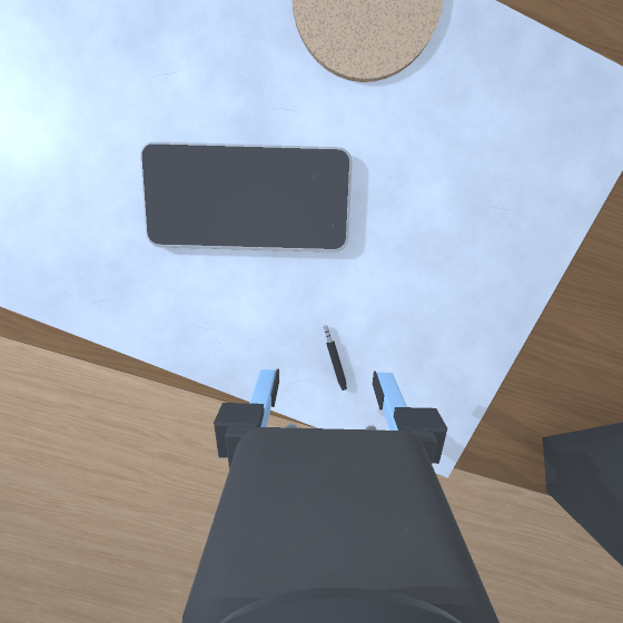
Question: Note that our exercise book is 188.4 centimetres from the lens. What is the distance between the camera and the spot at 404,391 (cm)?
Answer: 23.8

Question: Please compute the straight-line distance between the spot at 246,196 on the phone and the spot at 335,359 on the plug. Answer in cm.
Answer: 13.7

